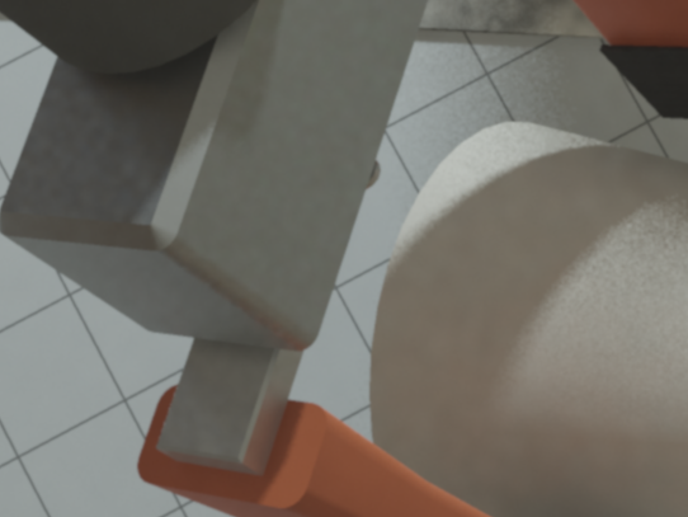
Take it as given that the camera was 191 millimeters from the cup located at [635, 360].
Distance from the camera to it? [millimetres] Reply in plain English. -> The depth is 191 millimeters.
